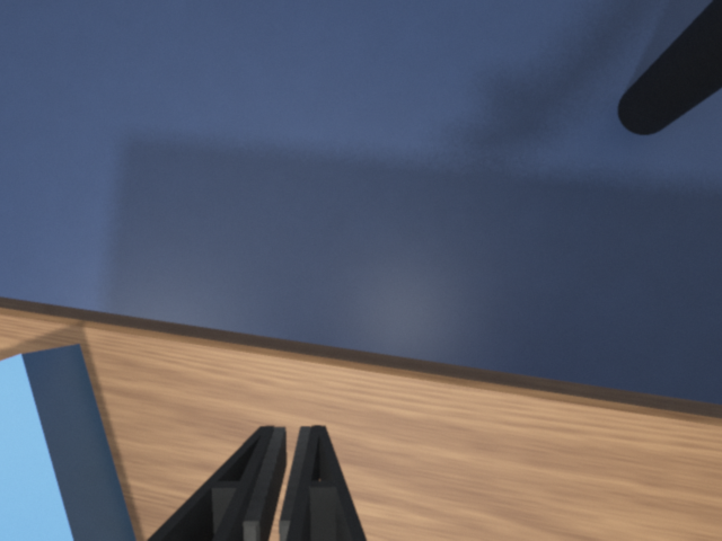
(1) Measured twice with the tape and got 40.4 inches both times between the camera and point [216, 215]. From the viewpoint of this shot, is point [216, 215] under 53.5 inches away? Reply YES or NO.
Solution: YES
